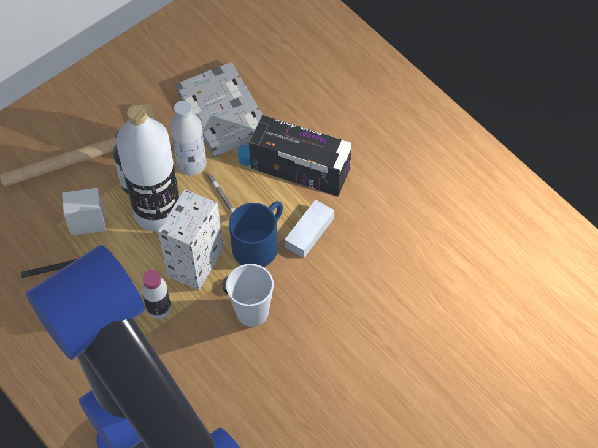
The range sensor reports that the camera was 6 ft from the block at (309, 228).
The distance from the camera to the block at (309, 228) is 6 ft.
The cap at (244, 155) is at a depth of 6 ft.
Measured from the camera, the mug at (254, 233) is 6 ft away.
